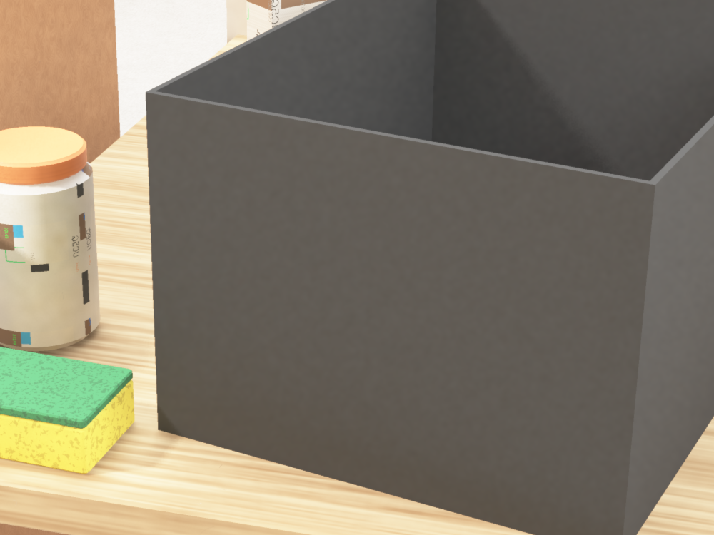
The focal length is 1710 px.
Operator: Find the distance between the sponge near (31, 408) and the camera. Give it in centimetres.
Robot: 101 centimeters.
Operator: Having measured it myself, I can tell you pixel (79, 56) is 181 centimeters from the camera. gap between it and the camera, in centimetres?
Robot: 181 centimeters.
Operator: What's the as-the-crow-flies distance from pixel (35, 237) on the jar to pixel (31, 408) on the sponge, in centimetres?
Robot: 15 centimeters.
